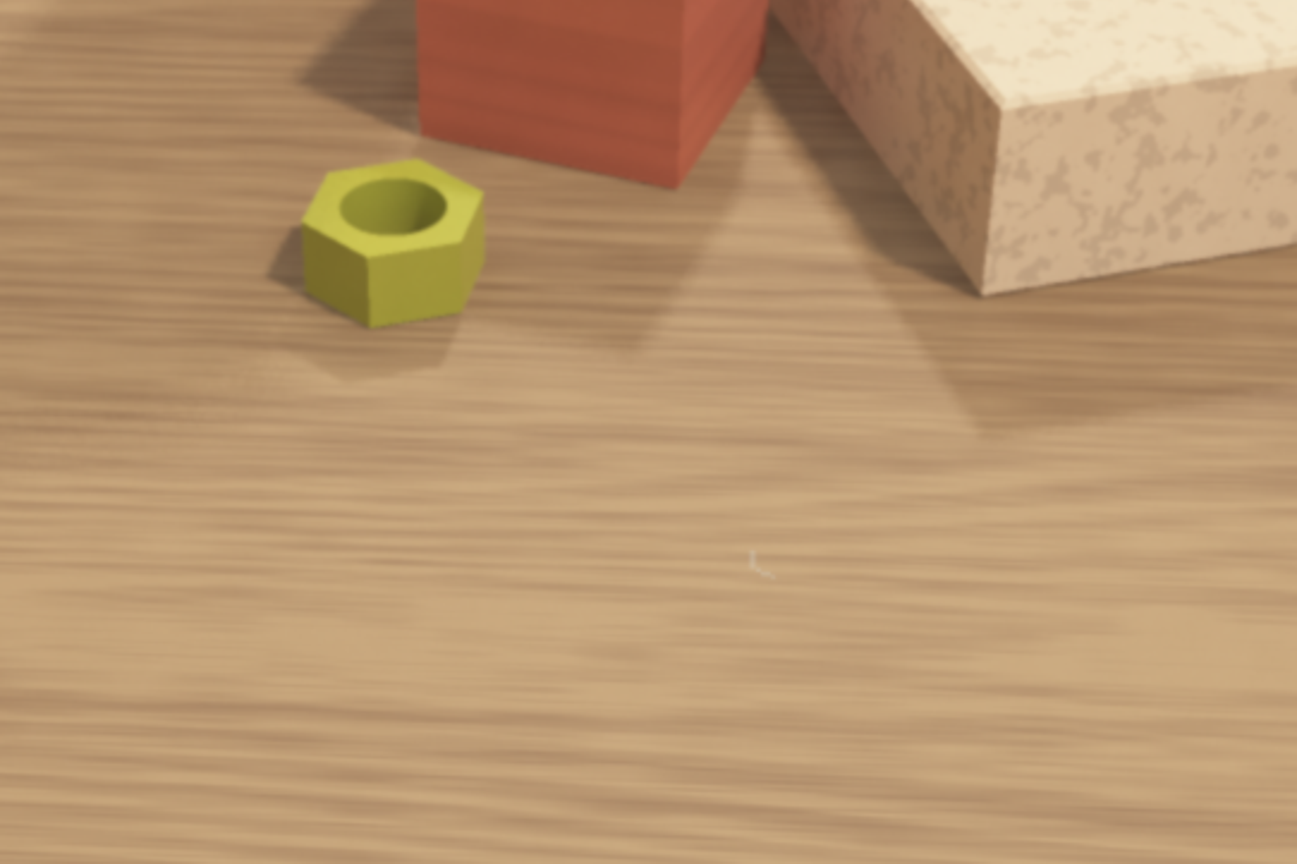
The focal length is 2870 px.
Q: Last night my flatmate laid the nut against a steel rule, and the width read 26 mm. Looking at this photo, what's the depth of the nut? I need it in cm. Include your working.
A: Real span: about 2.6 cm (given)
Edge pixels: (305, 247), (482, 238)
Span in pixels = sqrt((482 - 305)^2 + (247 - 238)^2) = 177 px
Distance = focal length * real span / span in pixels = 2870 * 2.6 / 177 = 42.2 cm
